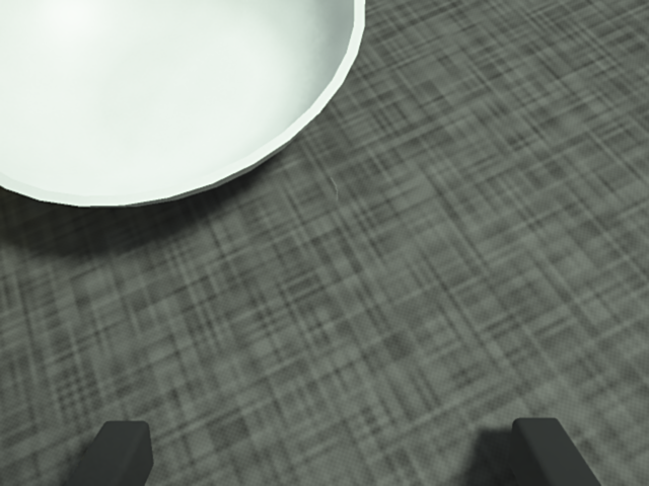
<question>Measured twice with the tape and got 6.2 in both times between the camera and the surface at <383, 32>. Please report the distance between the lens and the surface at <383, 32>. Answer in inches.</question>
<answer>6.2 in, as you mentioned.</answer>
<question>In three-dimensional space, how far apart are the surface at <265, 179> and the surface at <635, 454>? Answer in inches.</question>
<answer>Straight line: 3.8 in.</answer>
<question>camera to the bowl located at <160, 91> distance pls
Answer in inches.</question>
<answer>The camera is 5.9 in from the bowl located at <160, 91>.</answer>
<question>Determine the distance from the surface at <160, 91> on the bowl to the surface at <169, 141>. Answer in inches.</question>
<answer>Straight line: 0.7 in.</answer>
